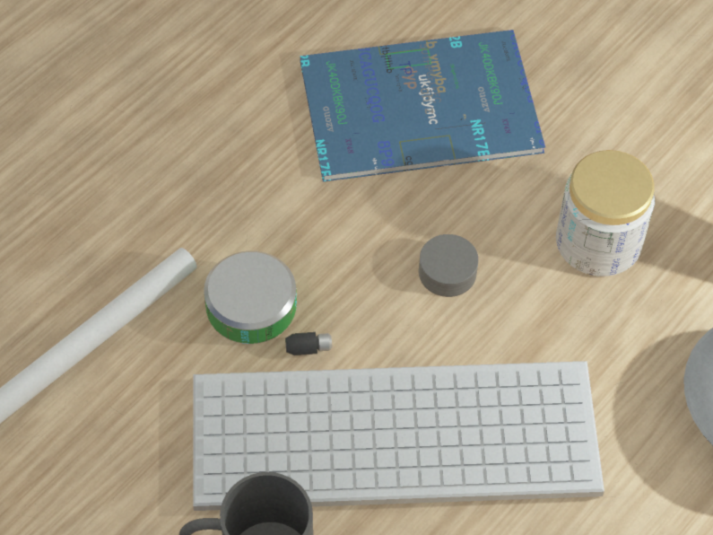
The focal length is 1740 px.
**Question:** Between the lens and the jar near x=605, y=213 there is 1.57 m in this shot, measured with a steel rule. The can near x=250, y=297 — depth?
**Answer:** That's 1.59 m.

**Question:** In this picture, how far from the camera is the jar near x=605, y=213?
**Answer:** It's 1.57 m, as stated.

